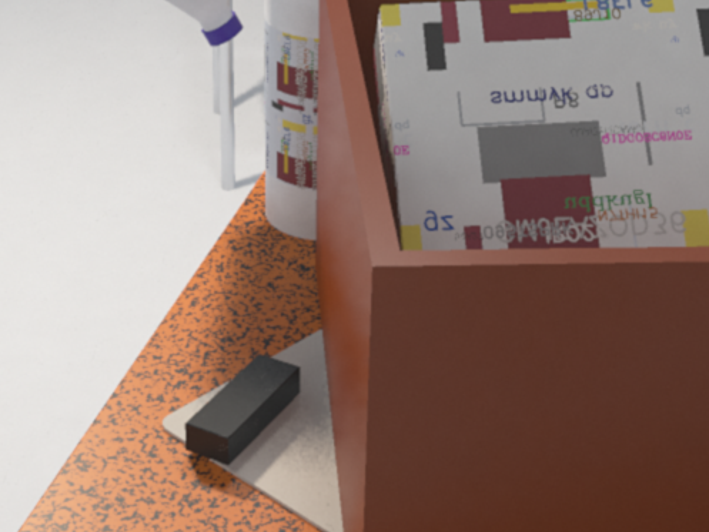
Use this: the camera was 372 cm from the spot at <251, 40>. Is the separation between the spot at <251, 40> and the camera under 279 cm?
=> No
